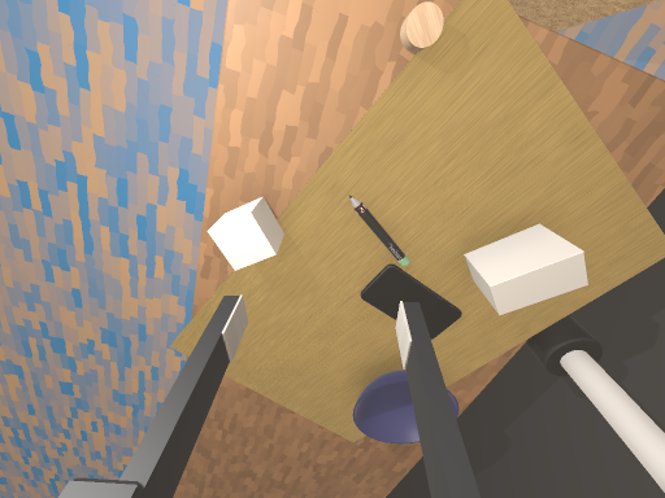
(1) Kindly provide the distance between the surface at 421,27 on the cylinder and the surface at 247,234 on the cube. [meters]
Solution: roughly 0.264m
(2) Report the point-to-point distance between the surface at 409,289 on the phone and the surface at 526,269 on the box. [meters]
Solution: roughly 0.148m
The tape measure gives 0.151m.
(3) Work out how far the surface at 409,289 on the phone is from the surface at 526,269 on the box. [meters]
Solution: 0.151m
